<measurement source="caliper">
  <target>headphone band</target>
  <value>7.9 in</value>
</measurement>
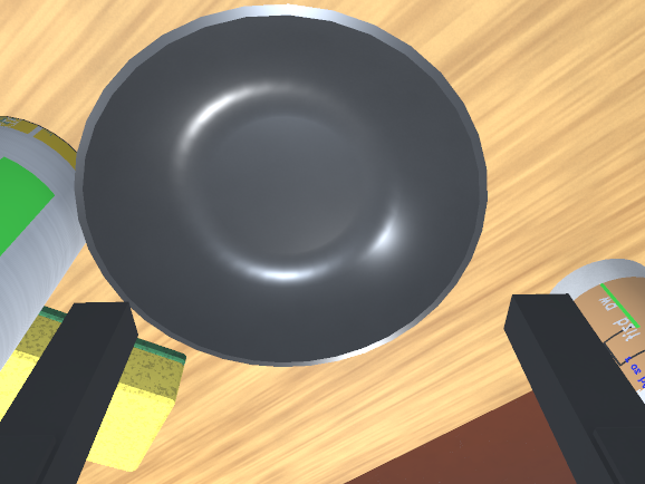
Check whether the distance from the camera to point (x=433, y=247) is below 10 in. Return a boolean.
true
